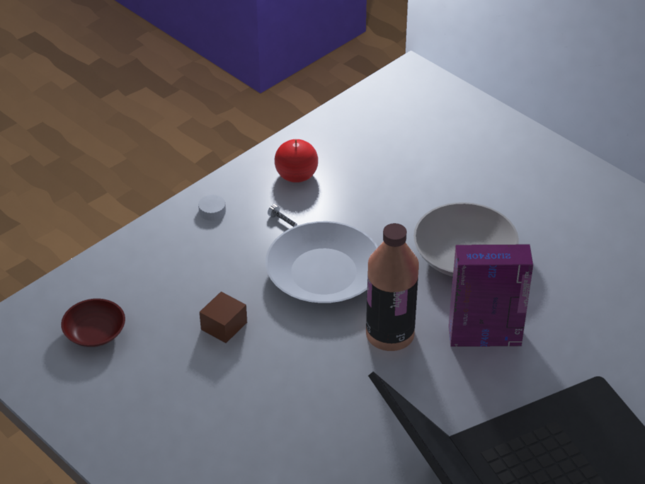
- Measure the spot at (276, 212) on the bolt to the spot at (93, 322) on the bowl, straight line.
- 0.32 m
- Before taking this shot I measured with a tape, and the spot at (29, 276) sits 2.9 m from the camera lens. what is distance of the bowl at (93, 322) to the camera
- 1.92 m
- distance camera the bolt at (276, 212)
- 2.07 m
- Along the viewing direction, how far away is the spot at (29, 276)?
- 2.9 m
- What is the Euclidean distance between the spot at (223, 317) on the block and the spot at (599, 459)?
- 0.53 m
